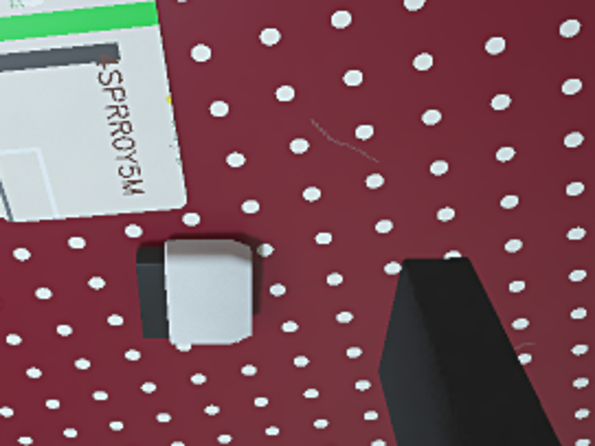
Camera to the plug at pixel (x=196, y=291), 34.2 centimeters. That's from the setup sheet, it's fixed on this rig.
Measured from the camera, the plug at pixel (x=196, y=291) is 34.2 centimeters away.
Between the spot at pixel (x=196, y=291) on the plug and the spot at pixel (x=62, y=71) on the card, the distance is 10.9 centimeters.
